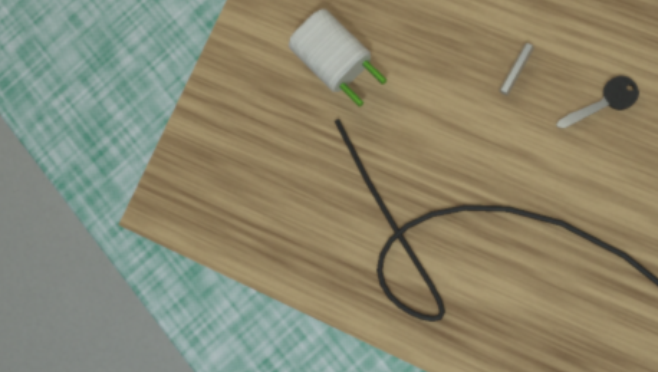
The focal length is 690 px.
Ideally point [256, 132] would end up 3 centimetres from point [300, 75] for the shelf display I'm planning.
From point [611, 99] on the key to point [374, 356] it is 20 centimetres.
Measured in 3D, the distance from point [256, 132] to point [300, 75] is 4 centimetres.
